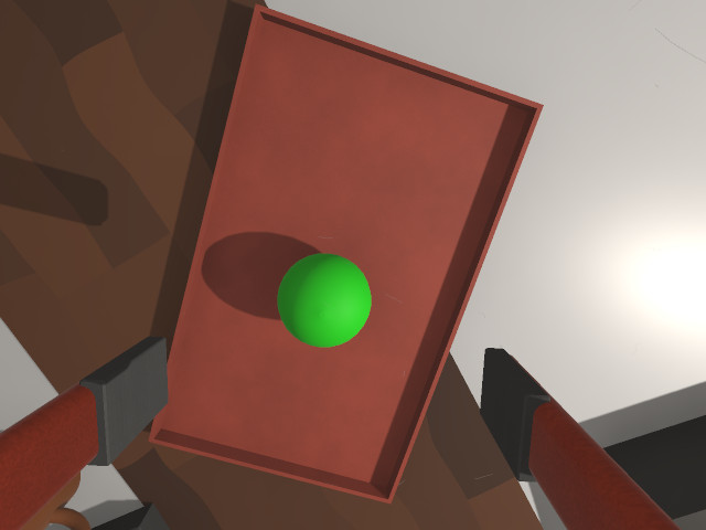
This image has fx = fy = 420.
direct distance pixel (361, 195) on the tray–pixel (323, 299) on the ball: 8 cm
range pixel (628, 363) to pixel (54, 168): 41 cm
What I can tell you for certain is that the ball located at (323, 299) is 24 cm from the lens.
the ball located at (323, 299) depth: 24 cm
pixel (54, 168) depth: 28 cm
